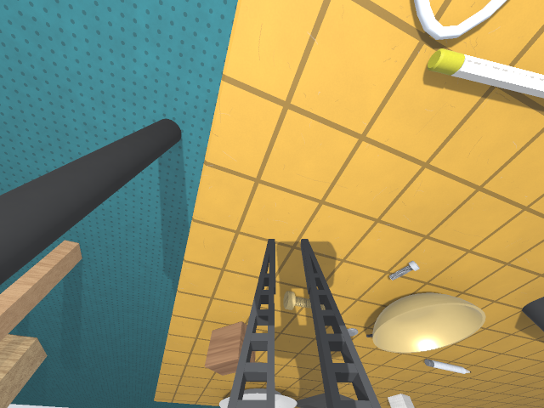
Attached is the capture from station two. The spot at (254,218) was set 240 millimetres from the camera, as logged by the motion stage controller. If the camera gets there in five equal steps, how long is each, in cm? 4.8 cm
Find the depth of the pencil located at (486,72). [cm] Around 15 cm
